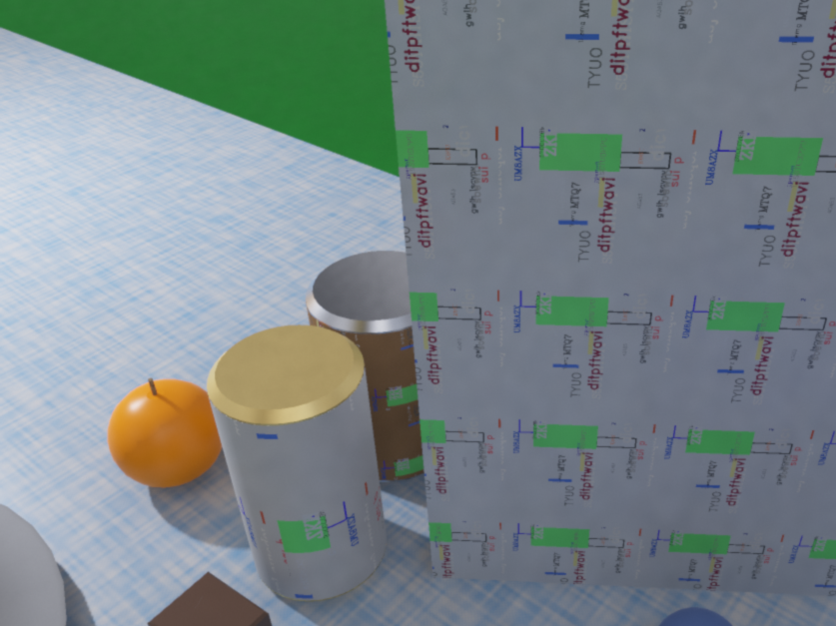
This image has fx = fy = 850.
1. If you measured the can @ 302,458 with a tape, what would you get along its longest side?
About 132 mm
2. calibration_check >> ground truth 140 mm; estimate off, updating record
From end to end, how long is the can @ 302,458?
140 mm
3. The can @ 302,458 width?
About 66 mm
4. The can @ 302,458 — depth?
About 370 mm
